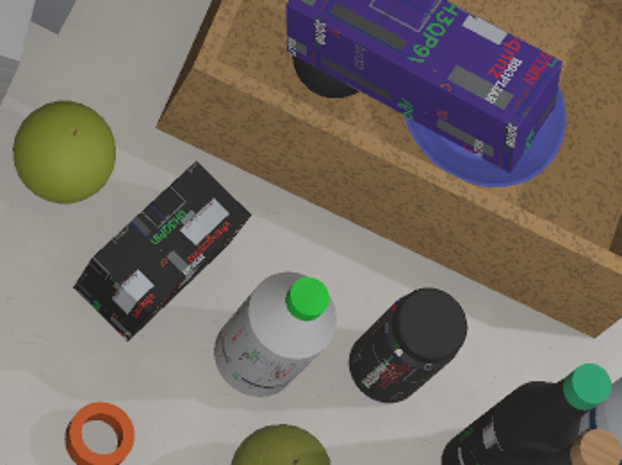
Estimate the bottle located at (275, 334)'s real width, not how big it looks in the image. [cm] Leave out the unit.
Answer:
7
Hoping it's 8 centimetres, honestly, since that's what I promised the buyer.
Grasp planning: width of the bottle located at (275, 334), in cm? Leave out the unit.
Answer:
7
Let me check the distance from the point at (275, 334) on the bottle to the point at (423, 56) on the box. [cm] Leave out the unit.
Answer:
24
